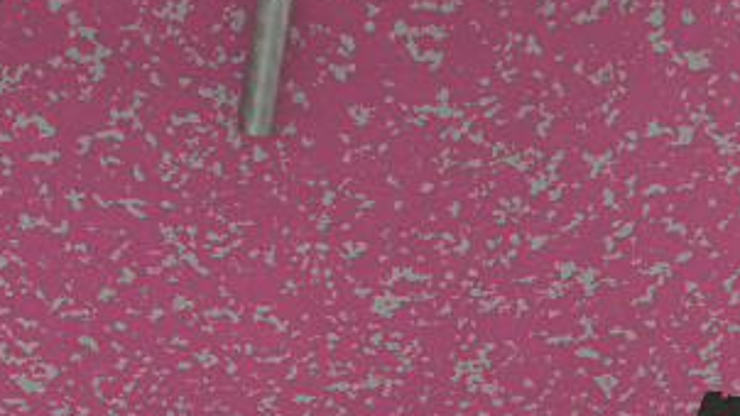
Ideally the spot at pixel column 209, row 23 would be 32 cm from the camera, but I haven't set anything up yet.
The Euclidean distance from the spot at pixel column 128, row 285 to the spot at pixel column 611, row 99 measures 12.7 cm.
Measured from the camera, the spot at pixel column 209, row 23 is 23.7 cm away.
